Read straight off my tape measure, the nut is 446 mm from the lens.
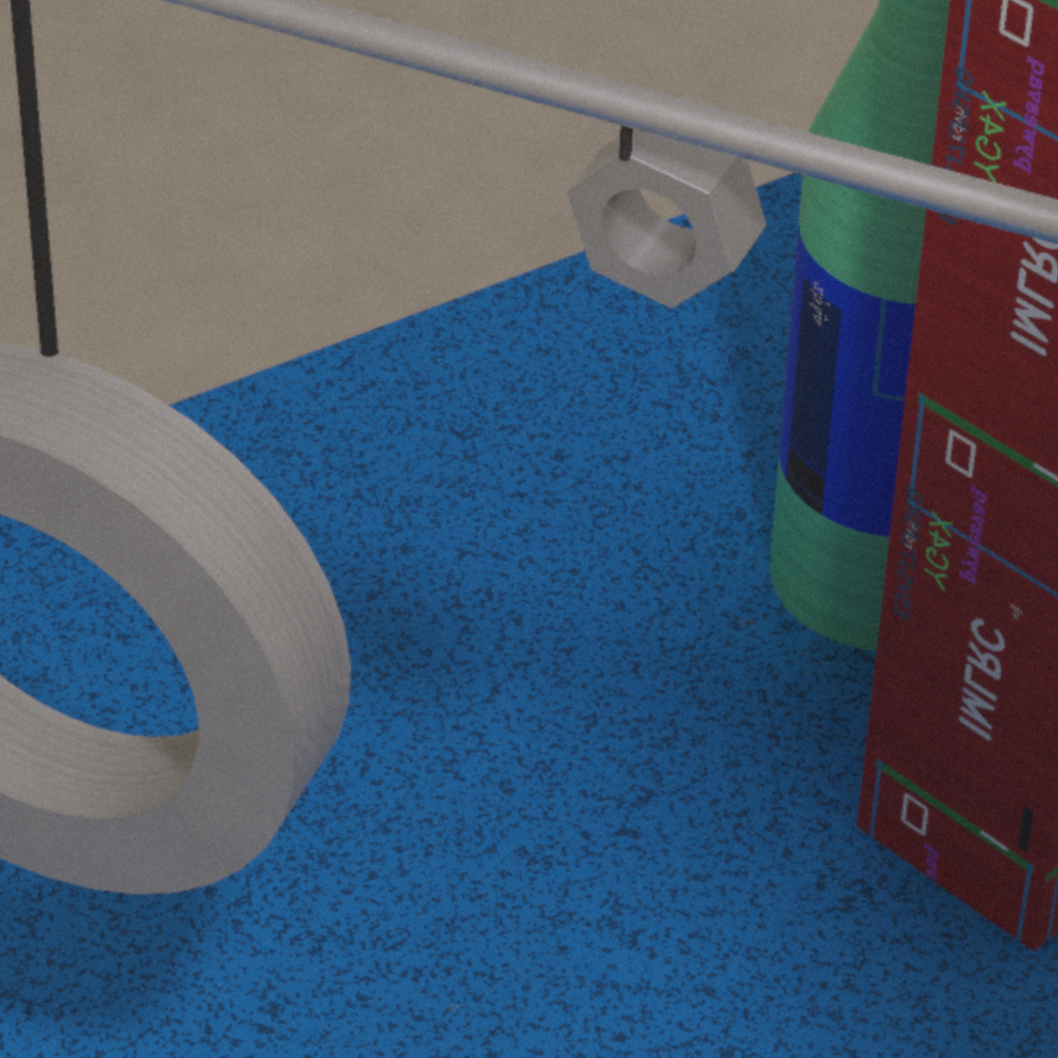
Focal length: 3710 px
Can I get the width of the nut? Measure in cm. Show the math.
Distance = 44.6 cm (from the question)
Endpoints: (582, 173), (746, 252)
Apparent size = sqrt((746 - 582)^2 + (252 - 173)^2) = 182 px
Physical size = distance * apparent size / focal length = 44.6 * 182 / 3710 = 2.2 cm
